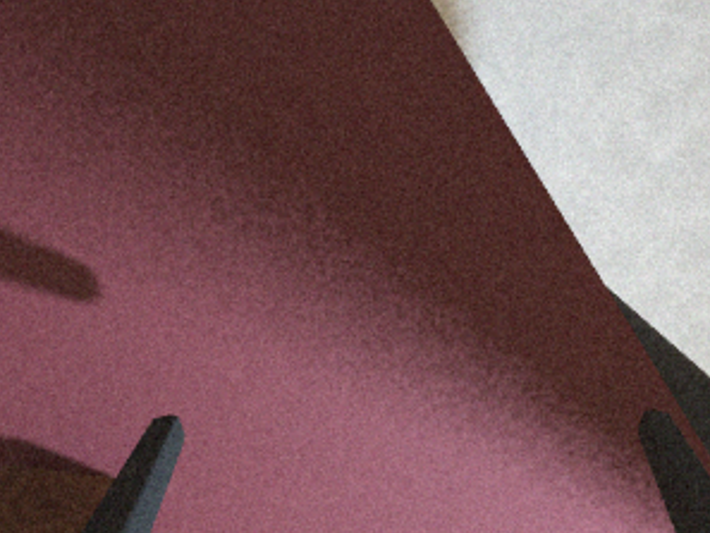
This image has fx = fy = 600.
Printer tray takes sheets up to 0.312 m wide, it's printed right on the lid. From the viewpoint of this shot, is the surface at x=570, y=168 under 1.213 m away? Yes
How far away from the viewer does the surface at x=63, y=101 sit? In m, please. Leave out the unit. 0.137
